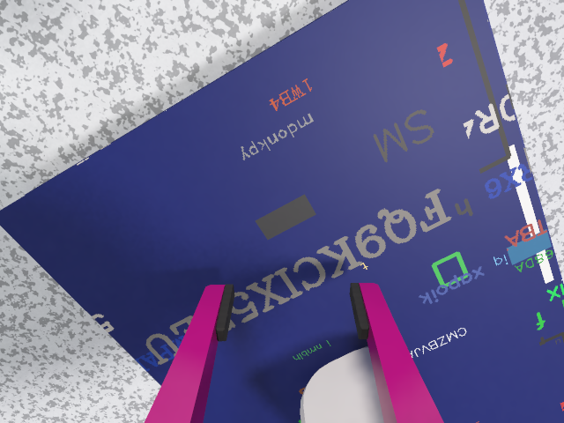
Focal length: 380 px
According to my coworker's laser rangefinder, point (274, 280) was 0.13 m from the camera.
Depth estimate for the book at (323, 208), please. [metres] 0.12
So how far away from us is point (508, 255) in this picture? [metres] 0.13
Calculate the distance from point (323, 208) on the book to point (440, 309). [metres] 0.06
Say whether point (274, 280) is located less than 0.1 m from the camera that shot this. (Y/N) N
